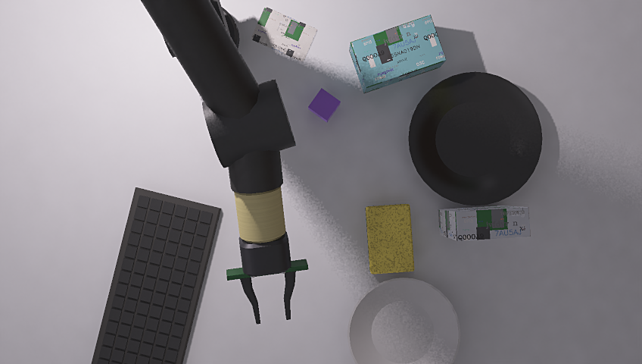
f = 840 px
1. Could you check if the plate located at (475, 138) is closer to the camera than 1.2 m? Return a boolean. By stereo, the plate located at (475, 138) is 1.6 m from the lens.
false
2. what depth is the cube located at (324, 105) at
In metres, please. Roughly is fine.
about 1.6 m
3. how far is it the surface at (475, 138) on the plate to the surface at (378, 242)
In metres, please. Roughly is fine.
about 0.3 m
